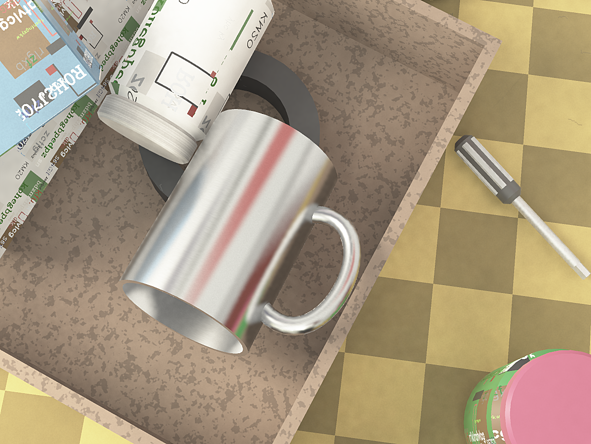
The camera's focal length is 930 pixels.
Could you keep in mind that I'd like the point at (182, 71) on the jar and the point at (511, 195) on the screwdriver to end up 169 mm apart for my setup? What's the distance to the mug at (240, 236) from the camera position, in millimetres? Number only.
474
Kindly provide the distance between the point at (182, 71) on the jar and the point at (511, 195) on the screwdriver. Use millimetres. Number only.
221
